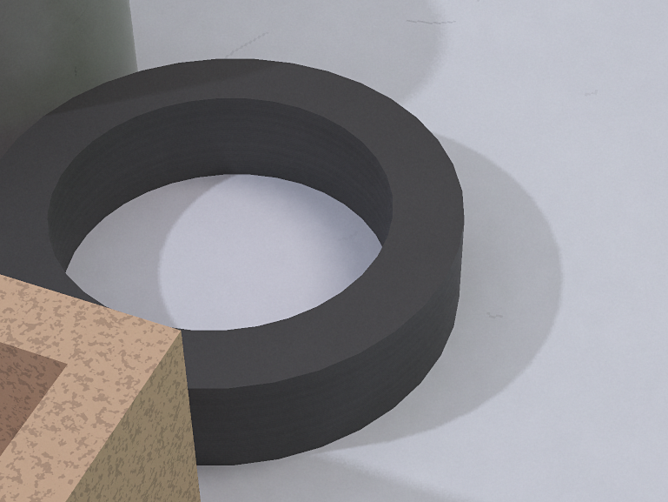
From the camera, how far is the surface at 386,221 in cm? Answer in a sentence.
Relative to the camera, the surface at 386,221 sits at a depth of 35.5 centimeters.

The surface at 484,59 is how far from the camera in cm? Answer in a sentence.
The camera is separated from the surface at 484,59 by 41.6 centimeters.

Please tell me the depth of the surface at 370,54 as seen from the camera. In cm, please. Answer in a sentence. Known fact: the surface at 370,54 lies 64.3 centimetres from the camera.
Along the camera's viewing axis, the surface at 370,54 is 64.3 centimeters out.

